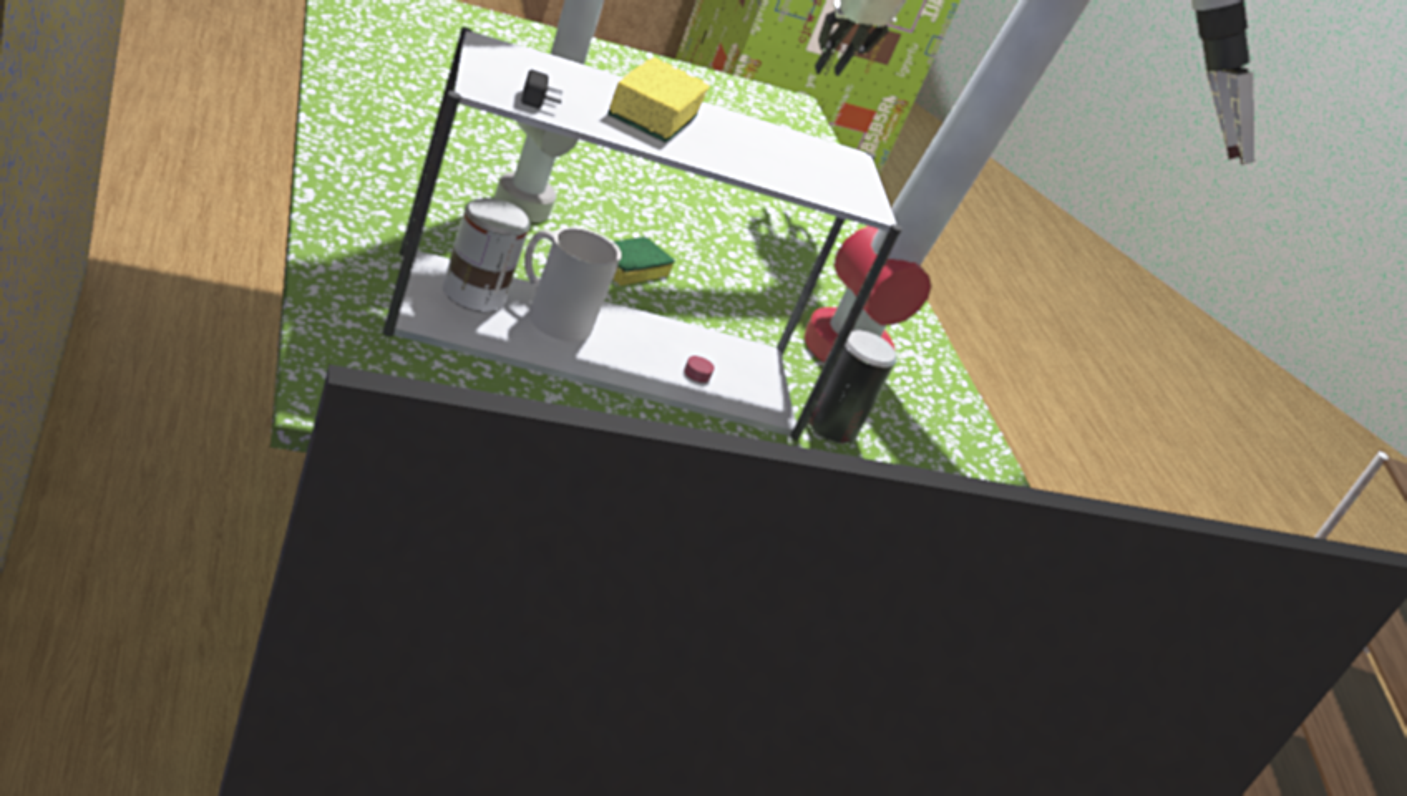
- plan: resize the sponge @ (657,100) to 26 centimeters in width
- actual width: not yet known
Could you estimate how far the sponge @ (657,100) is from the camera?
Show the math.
Physical span ≈ 8.8 cm
Edges: (619, 81), (694, 117)
Span in the image = sqrt((694 - 619)^2 + (117 - 81)^2) = 83 px
Focal length ≈ 1450 px
Distance = focal length * physical span / span in the image = 1450 * 8.8 / 83 = 153.7 cm
